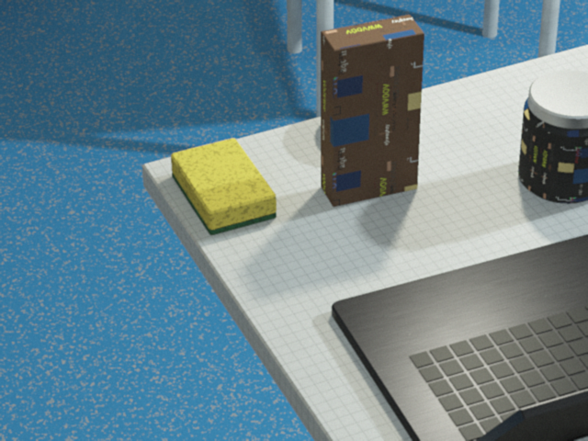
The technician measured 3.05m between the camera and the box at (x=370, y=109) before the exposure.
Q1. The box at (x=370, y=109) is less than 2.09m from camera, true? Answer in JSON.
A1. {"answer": false}

